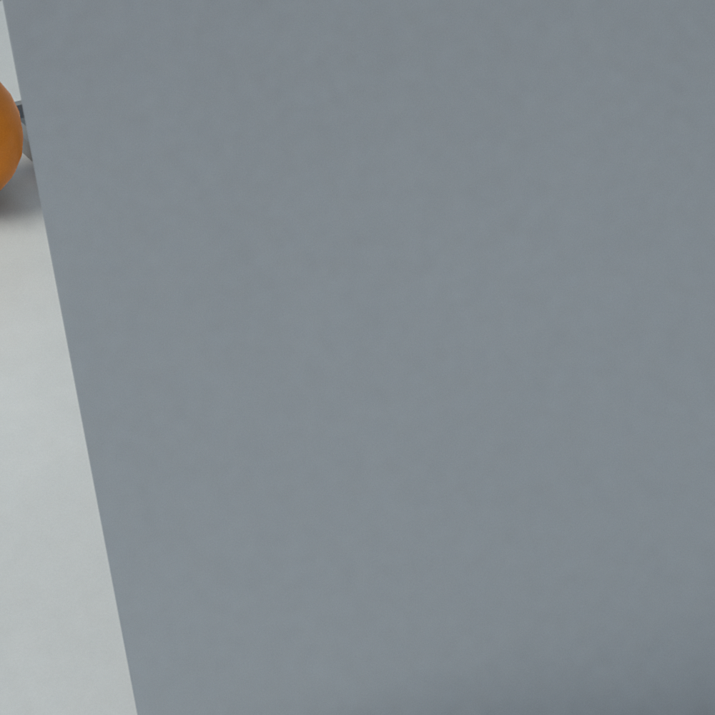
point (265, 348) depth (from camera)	20.1 centimetres.
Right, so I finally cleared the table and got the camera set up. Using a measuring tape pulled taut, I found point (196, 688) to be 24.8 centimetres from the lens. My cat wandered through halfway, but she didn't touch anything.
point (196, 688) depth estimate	24.8 centimetres.
